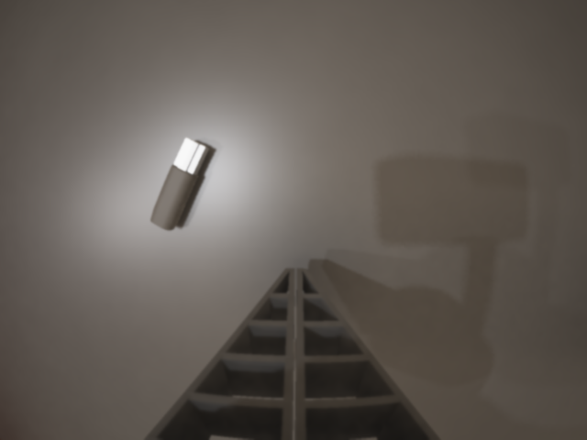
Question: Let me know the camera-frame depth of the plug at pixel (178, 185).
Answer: The camera is 5.5 inches from the plug at pixel (178, 185).

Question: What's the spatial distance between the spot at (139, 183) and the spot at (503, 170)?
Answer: The distance is about 8.2 inches.

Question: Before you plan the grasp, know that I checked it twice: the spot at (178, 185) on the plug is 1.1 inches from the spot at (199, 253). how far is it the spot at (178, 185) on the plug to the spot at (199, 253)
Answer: 1.1 inches

